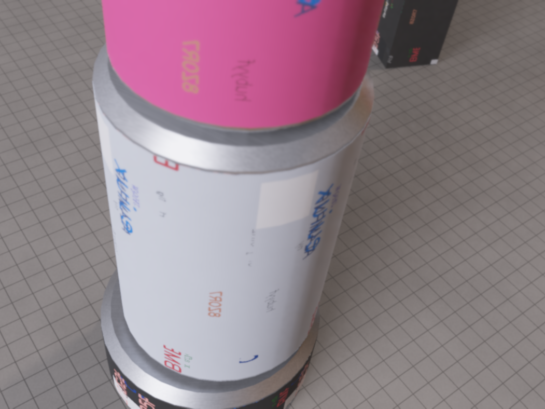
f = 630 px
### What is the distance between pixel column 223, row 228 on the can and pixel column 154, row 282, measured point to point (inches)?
1.5 inches

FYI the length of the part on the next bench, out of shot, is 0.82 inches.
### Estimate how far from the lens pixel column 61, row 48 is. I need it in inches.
15.8 inches

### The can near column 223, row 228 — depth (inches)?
6.2 inches

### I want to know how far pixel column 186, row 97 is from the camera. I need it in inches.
5.4 inches

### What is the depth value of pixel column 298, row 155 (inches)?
5.8 inches

